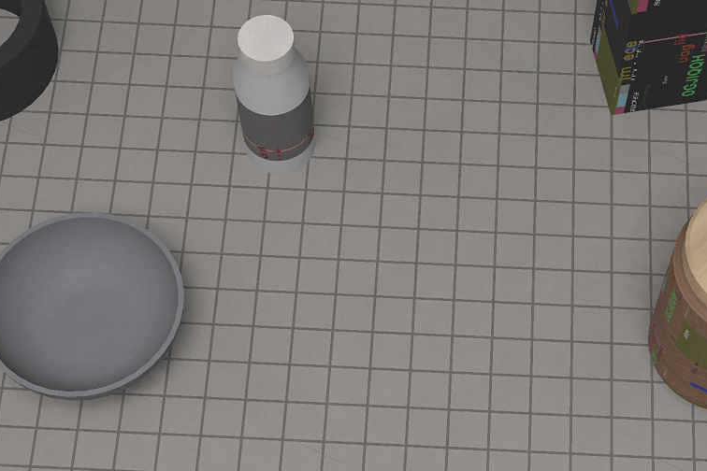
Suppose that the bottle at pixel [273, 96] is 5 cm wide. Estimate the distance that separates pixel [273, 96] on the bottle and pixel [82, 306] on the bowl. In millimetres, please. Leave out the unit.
200

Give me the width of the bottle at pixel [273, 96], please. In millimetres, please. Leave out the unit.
50

